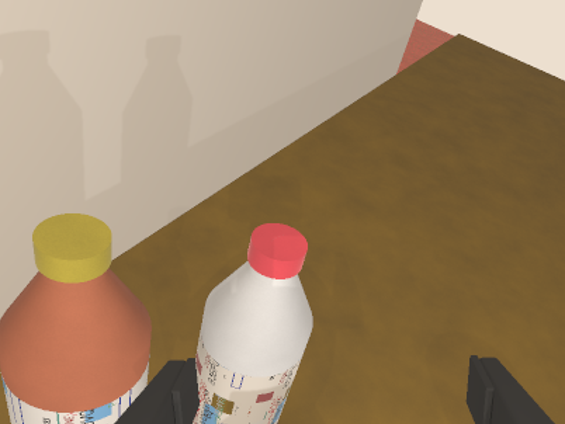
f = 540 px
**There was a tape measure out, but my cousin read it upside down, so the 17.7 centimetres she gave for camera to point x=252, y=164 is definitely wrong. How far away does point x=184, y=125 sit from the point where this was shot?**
Roughly 73.9 centimetres

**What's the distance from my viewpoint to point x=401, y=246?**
Roughly 61.4 centimetres

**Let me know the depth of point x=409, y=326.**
Roughly 51.3 centimetres

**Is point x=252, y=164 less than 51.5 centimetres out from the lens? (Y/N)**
N

